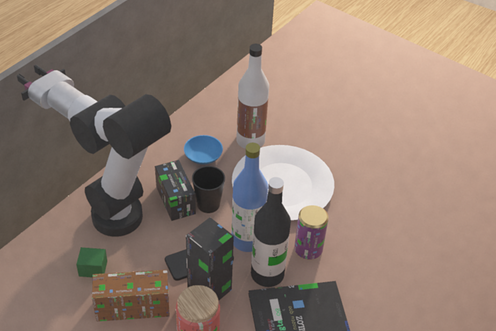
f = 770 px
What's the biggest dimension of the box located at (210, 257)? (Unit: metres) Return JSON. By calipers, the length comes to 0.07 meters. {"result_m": 0.07}
